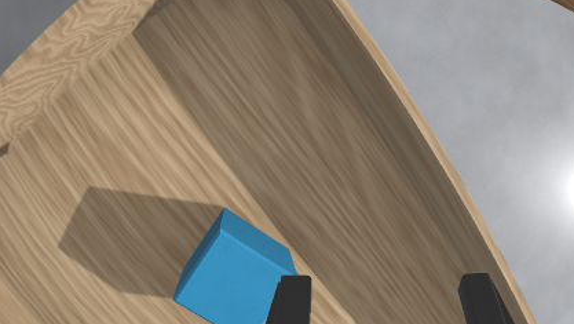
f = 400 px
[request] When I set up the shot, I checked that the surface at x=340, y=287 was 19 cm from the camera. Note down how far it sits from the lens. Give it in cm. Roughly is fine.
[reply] 19 cm
